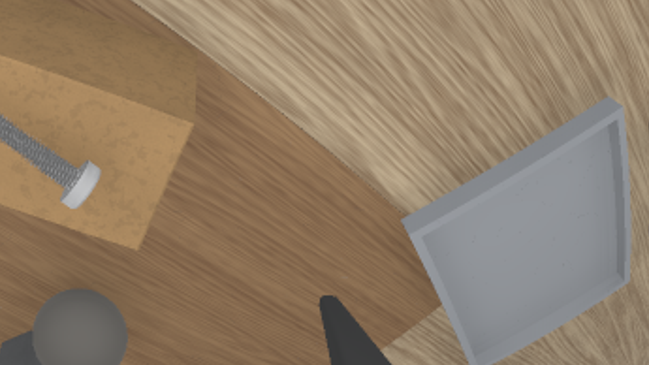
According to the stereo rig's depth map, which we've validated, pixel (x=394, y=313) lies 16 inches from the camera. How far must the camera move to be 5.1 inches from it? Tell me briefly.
Going by the figure you gave, it's 10.9 inches.
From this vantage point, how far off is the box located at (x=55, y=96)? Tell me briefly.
The camera is 6.2 inches from the box located at (x=55, y=96).
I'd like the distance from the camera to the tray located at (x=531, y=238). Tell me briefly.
That's 15.3 inches.
